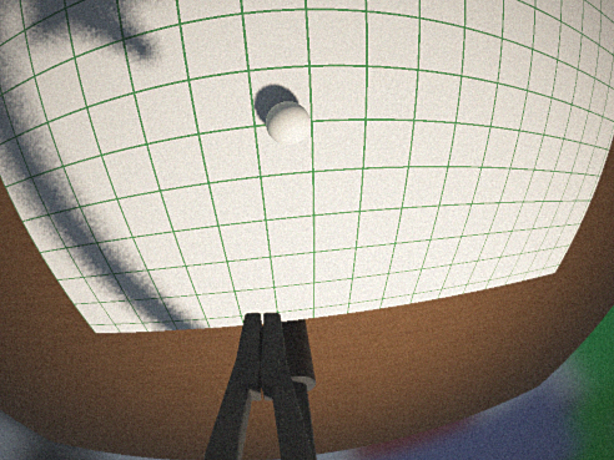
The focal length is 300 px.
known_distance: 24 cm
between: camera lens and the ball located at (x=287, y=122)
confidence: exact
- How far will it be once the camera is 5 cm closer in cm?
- That would be 19 cm.
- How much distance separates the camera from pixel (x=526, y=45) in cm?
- The depth is 24.5 cm.
